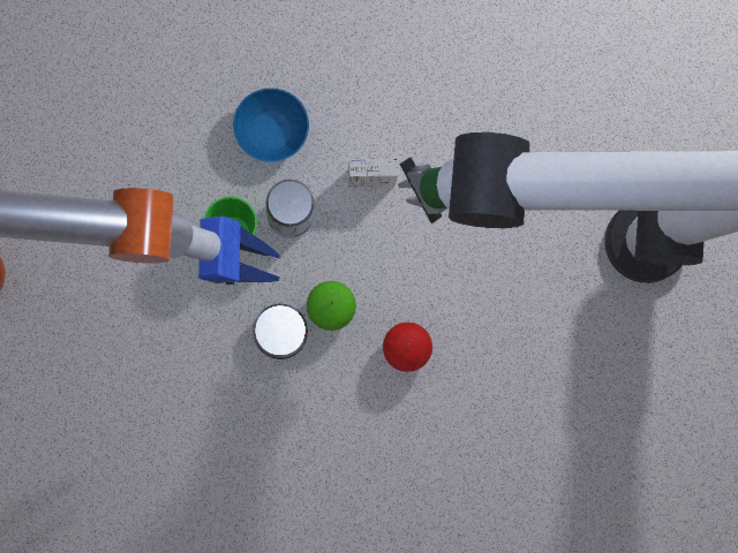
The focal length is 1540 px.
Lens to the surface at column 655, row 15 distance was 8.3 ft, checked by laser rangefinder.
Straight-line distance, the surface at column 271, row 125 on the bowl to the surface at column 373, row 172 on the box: 0.7 ft.
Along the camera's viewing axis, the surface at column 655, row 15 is 8.3 ft out.
